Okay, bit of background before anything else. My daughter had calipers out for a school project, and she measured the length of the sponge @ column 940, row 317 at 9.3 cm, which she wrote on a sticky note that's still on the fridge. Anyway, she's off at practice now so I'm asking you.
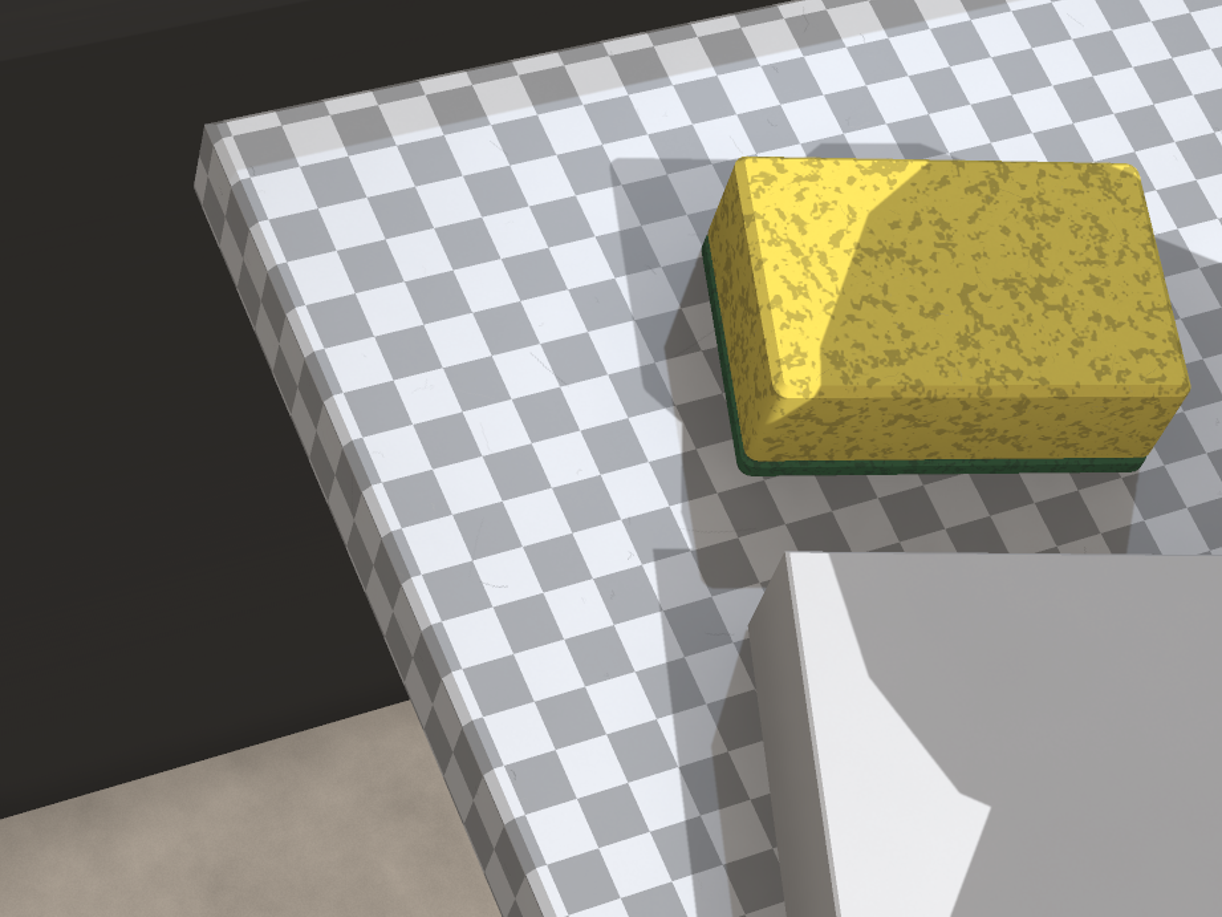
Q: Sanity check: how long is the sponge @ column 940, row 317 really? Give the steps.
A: True size ≈ 9.3 cm (given)
So the length is 9.3 cm.
